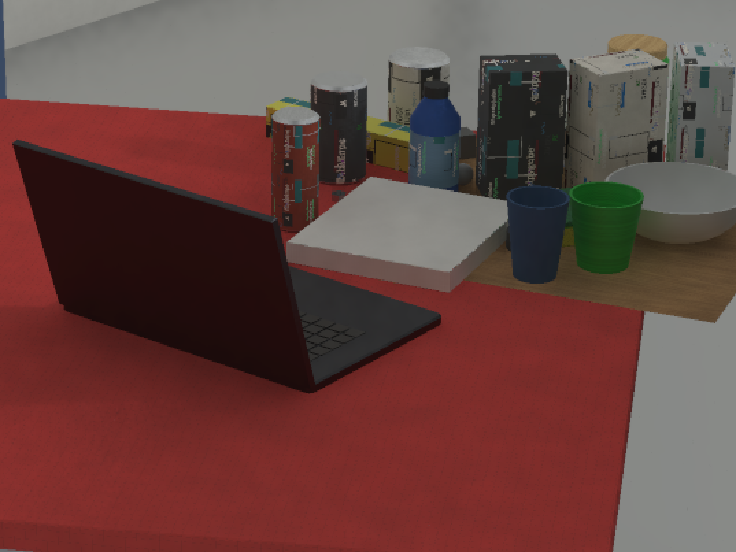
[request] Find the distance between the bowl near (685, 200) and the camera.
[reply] Estimated at 10.5 ft.
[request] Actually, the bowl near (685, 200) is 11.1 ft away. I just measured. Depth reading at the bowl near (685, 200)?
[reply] The camera is 11.1 ft from the bowl near (685, 200).
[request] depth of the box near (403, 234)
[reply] The camera is 10.6 ft from the box near (403, 234).
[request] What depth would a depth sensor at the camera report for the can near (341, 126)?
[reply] It's 11.2 ft away.
